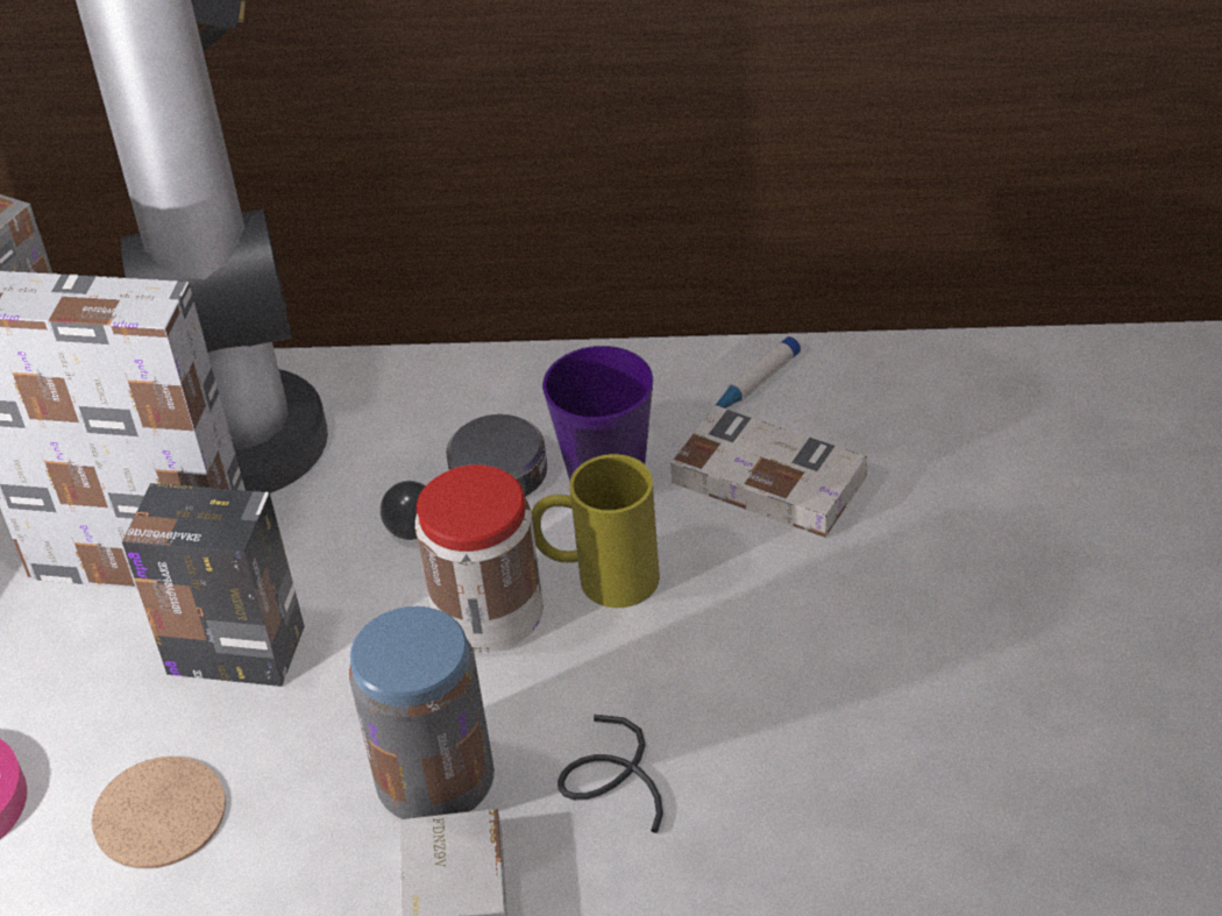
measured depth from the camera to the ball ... 1.65 metres
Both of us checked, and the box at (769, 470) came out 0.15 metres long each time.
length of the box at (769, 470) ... 0.15 metres
